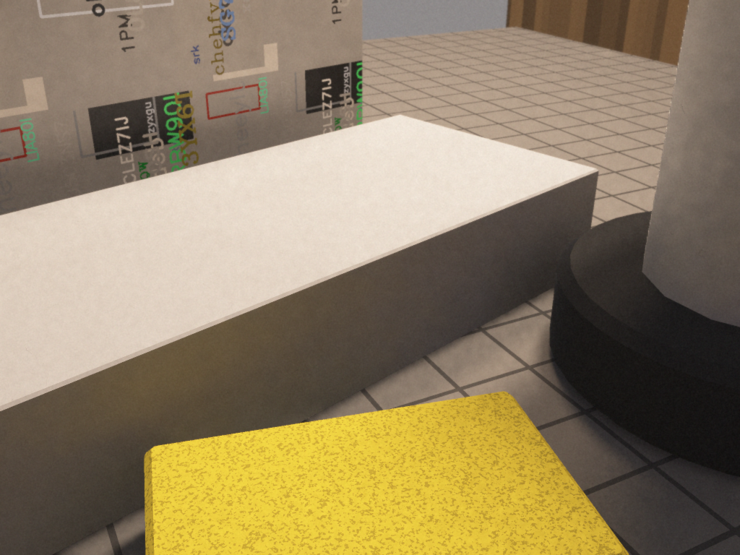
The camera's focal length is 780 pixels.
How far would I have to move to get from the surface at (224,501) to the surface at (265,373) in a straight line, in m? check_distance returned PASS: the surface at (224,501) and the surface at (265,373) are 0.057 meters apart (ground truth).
0.057 meters
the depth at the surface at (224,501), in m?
0.188 meters
